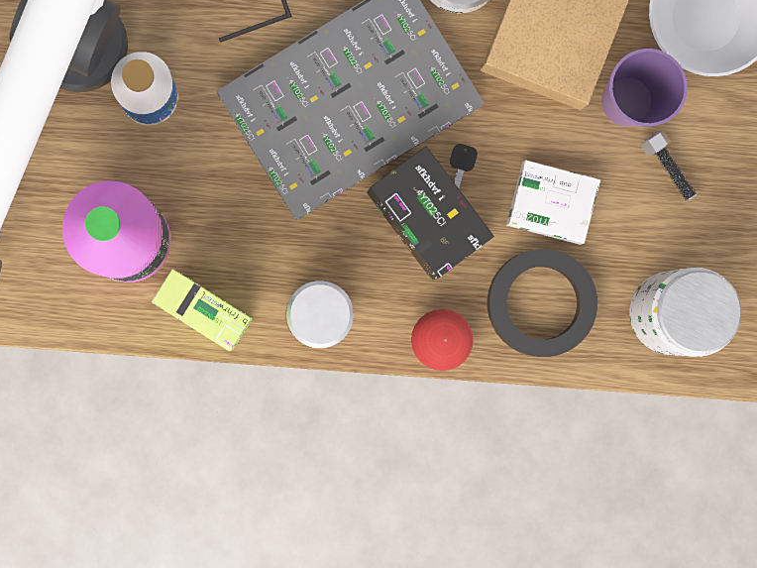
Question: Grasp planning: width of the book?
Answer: About 0.5ft across.

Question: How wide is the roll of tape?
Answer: 0.4ft, roughly.

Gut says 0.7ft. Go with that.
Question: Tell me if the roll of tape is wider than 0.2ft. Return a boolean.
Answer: true

